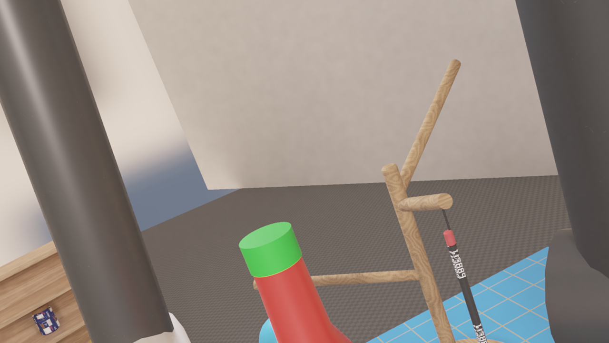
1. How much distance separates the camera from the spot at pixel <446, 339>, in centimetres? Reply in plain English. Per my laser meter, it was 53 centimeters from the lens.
That's 53 centimeters.
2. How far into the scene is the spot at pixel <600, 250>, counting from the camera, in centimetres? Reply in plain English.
It's 30 centimeters away.
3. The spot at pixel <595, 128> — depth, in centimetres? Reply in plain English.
It's 28 centimeters away.
